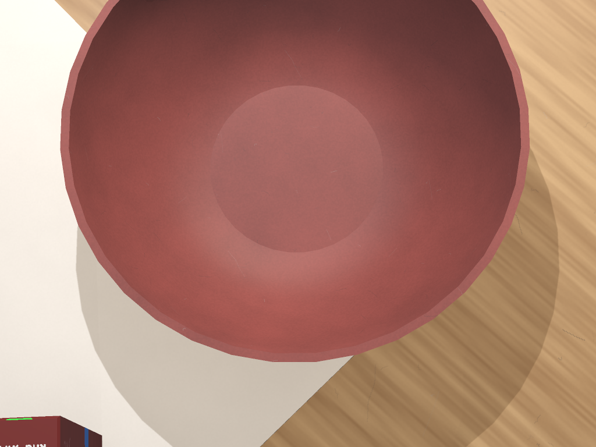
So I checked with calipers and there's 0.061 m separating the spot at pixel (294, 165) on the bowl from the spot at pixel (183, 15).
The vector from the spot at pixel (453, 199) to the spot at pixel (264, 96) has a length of 0.074 m.
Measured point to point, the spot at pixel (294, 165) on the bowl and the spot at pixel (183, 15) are 0.061 m apart.
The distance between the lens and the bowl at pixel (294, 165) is 0.461 m.
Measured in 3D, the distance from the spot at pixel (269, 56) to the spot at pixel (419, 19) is 0.053 m.
